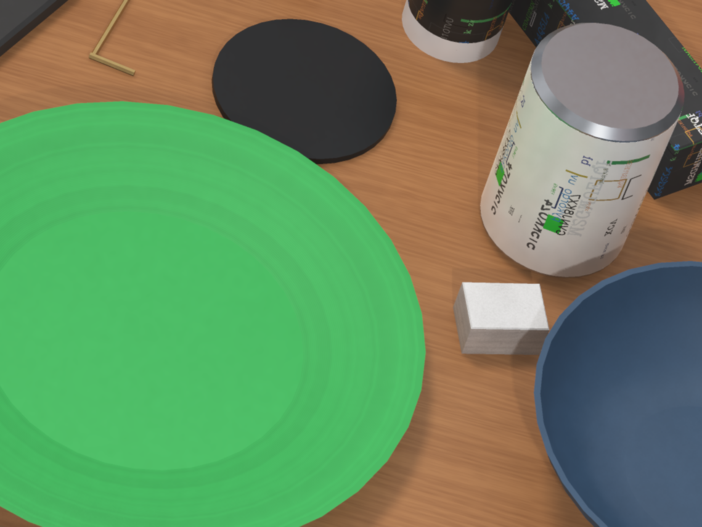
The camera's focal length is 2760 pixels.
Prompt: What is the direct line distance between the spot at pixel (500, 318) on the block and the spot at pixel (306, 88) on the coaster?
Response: 0.17m

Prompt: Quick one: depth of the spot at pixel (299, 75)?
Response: 1.39m

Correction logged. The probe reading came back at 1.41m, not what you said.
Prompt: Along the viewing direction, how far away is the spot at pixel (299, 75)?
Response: 1.41m

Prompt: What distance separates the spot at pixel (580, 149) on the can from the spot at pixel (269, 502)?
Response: 0.22m

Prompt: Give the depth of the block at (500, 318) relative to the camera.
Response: 1.31m

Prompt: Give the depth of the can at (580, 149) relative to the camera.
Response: 1.29m

